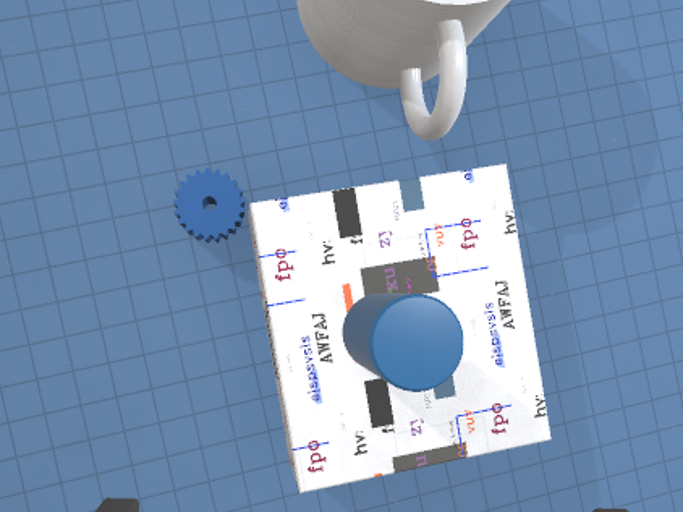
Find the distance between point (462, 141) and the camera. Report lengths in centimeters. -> 31 cm
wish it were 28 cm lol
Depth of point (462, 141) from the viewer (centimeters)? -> 31 cm
